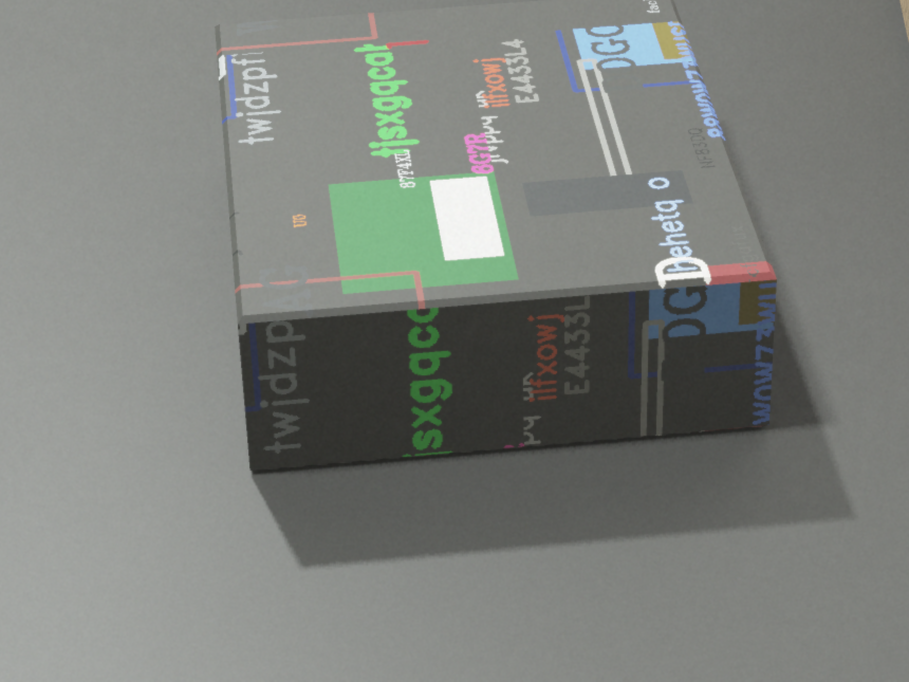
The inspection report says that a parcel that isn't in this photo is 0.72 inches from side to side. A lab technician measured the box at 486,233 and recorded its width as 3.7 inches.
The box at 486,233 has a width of 3.7 inches.
